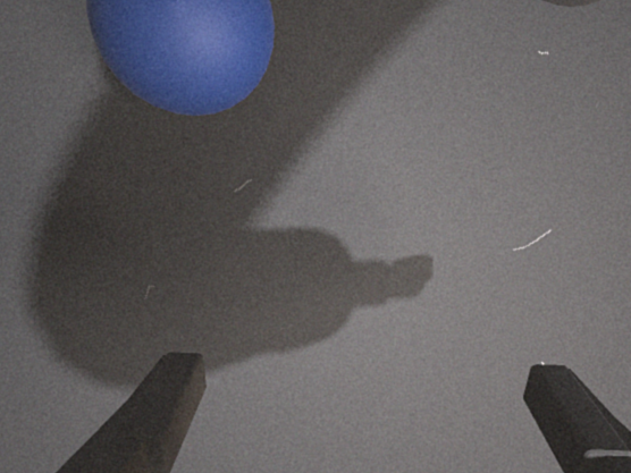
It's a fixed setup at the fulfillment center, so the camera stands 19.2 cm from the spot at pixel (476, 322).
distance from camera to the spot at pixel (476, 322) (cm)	19.2
